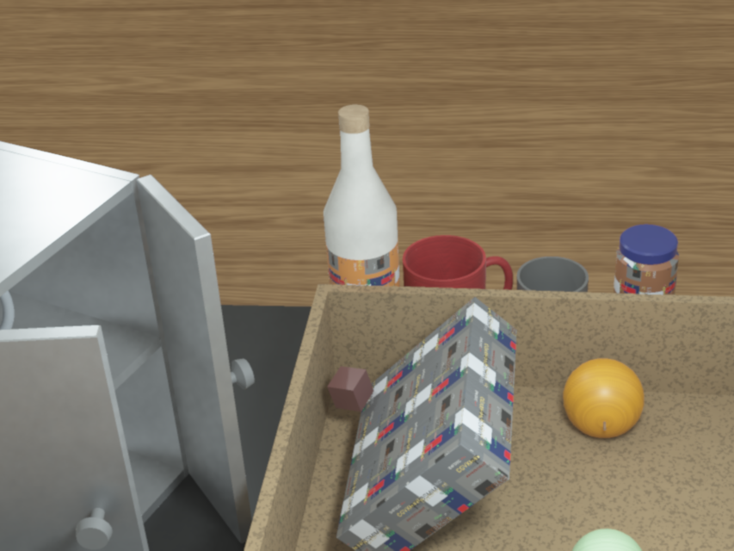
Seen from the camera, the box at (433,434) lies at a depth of 109.4 centimeters.
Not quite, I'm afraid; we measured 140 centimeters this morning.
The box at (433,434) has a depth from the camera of 140 centimeters.
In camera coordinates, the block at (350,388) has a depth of 158.3 centimeters.
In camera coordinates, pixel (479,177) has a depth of 407.8 centimeters.
